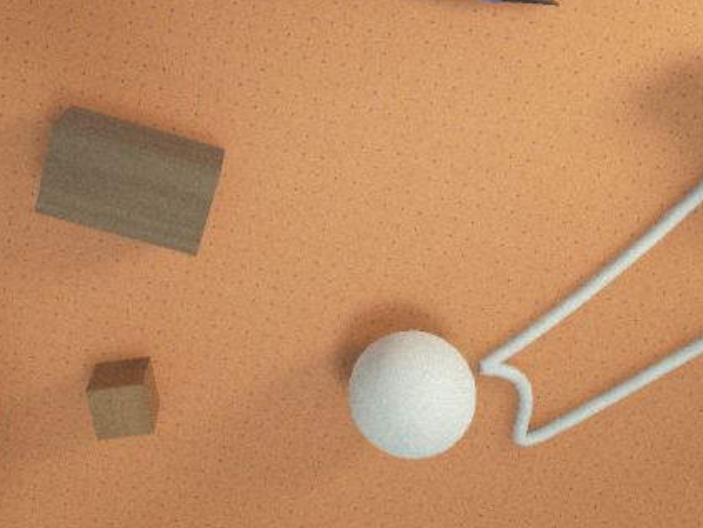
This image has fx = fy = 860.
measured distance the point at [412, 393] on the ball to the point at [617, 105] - 152 millimetres
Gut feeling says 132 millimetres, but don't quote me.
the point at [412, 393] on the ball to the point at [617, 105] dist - 152 millimetres
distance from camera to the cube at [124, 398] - 382 millimetres
